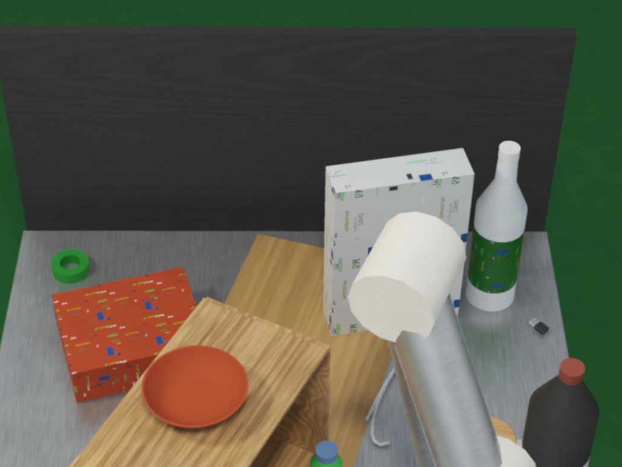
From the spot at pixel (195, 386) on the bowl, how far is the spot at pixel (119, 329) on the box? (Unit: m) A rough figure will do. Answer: 0.3m
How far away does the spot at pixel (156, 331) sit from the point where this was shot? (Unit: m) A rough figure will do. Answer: 2.1m
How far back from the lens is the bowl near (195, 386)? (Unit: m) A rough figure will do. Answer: 1.8m
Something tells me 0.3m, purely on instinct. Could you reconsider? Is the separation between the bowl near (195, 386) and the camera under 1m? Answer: No
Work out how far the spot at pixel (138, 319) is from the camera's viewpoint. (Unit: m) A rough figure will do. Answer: 2.1m
